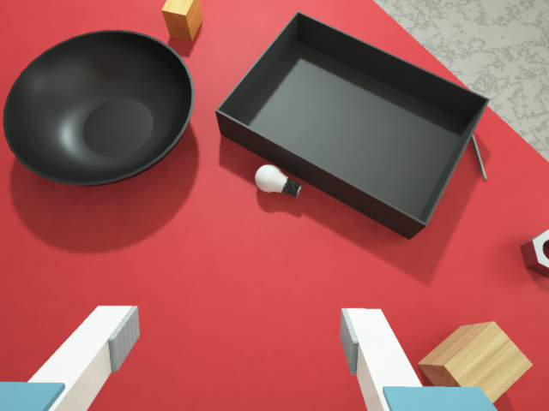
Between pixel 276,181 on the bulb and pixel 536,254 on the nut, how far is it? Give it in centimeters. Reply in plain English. The segment joining pixel 536,254 on the nut and pixel 276,181 on the bulb has a length of 25.9 cm.
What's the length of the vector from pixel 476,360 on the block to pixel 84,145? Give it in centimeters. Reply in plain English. In the real scene, pixel 476,360 on the block and pixel 84,145 are separated by 43 cm, point to point.
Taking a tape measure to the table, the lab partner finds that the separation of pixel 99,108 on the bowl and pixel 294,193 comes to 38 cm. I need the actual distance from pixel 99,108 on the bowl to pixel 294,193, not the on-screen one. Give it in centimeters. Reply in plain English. The 3D distance between pixel 99,108 on the bowl and pixel 294,193 comes to 38 cm.
